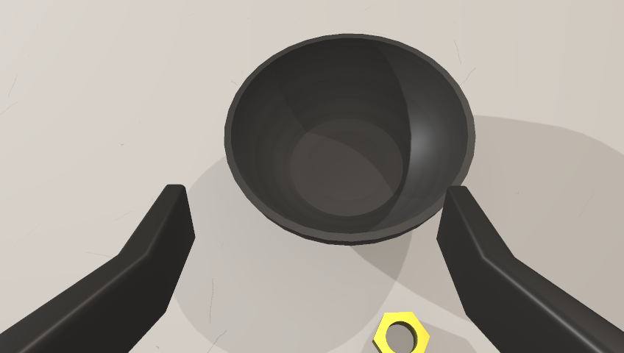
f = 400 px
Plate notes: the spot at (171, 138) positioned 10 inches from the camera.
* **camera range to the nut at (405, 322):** 7 inches.
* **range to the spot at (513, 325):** 4 inches.
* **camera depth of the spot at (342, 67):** 9 inches.
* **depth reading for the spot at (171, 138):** 10 inches.
